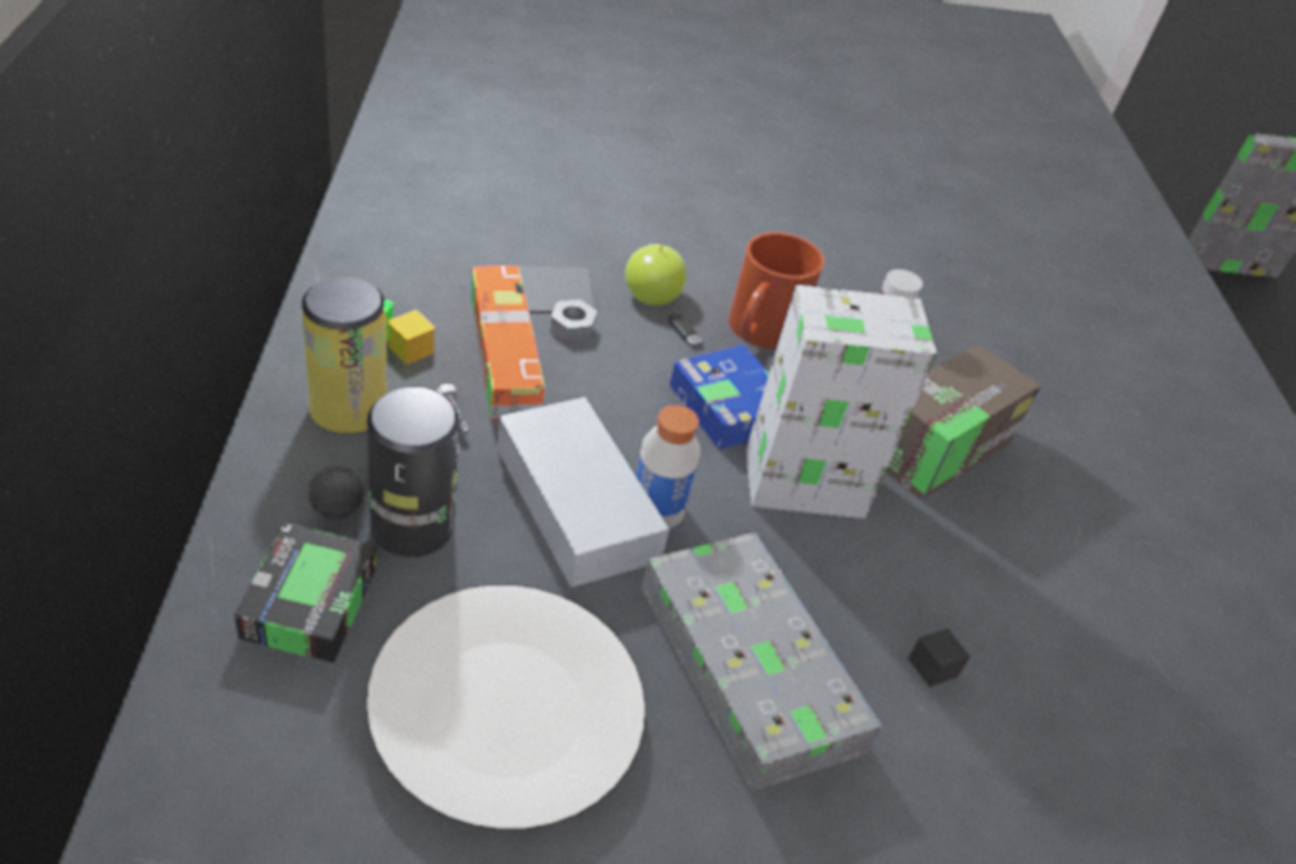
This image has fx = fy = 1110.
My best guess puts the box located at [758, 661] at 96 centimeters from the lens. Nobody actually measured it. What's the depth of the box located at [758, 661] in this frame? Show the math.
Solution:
Real span ≈ 17.7 cm
Edge pixels: (702, 548), (821, 768)
Span in pixels = √((821 - 702)² + (768 - 548)²) = 250 px
Distance = focal length × real span / span in pixels = 1110 × 17.7 / 250 = 78.6 cm
